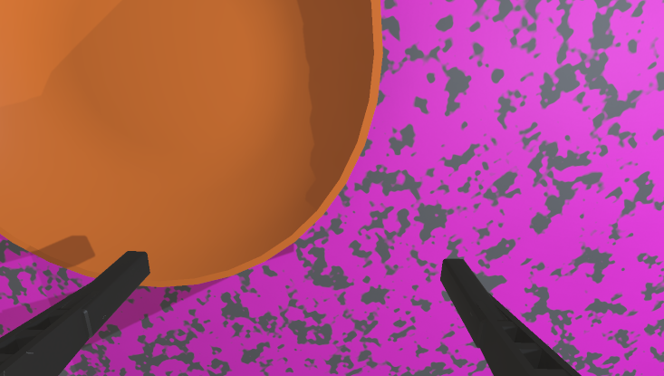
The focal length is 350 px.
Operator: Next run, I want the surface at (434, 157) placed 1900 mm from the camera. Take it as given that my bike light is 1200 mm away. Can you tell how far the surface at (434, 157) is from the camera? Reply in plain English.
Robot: It's roughly 170 mm from the lens.
